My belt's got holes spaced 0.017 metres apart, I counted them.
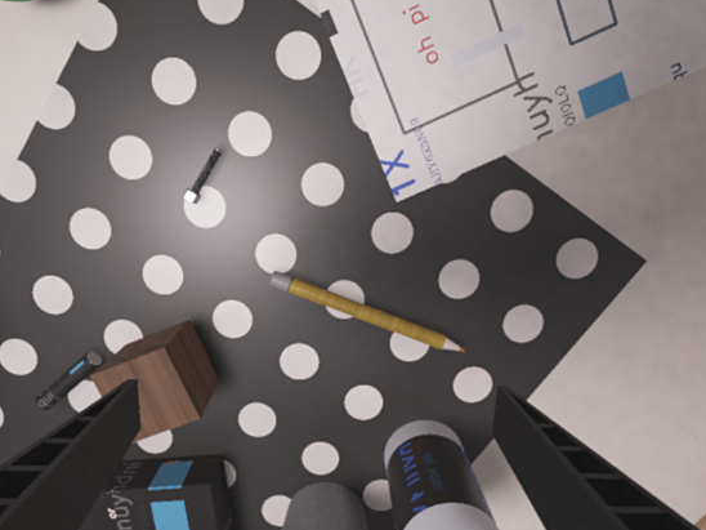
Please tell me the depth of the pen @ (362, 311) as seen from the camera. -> 0.261 metres
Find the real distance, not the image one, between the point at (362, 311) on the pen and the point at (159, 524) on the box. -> 0.168 metres
